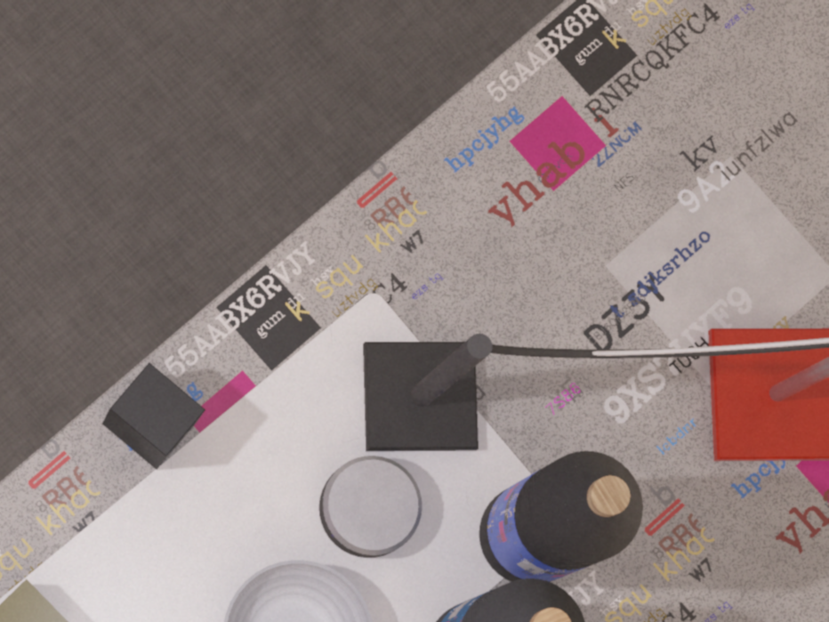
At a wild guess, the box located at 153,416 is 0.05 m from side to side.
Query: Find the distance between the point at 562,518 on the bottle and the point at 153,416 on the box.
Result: 0.36 m.
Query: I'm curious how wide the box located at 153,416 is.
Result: 0.06 m.
